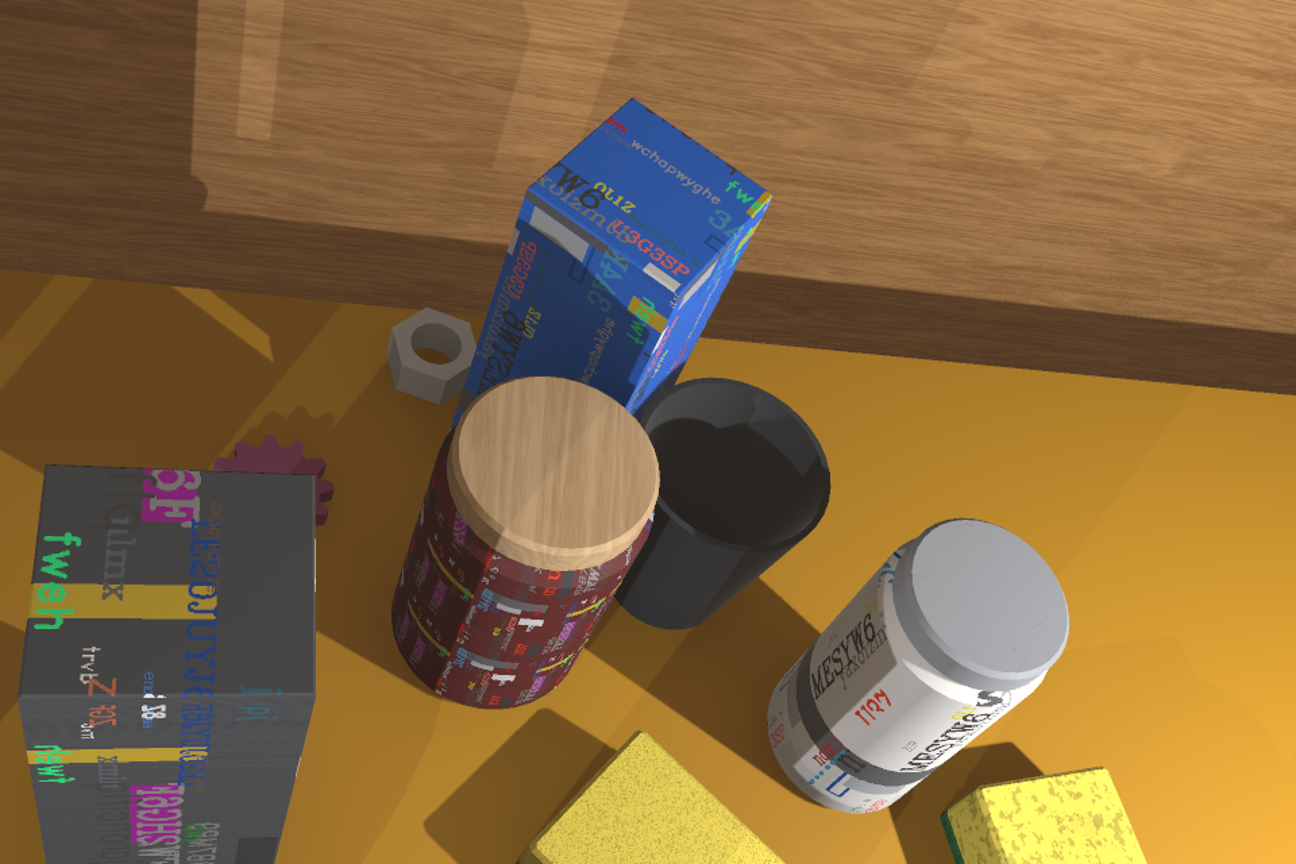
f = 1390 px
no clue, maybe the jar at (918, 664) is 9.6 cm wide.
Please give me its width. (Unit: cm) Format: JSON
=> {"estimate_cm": 7}
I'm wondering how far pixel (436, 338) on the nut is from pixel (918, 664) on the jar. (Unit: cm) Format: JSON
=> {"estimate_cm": 29.8}
